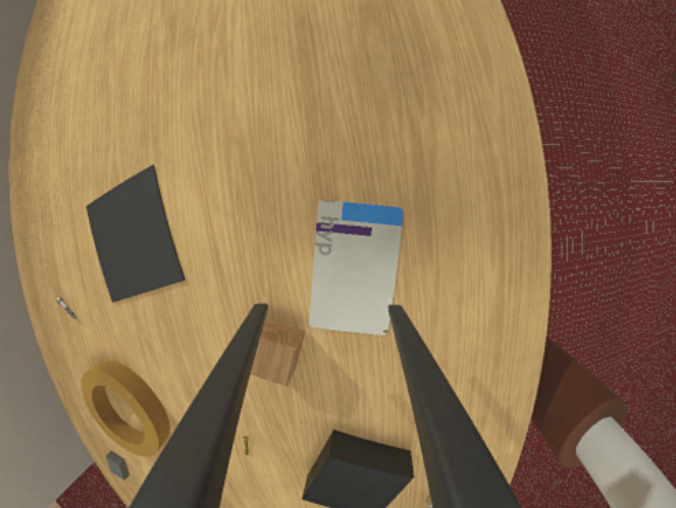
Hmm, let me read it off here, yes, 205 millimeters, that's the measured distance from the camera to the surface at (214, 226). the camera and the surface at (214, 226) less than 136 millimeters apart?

no

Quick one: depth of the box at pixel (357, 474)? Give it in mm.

192

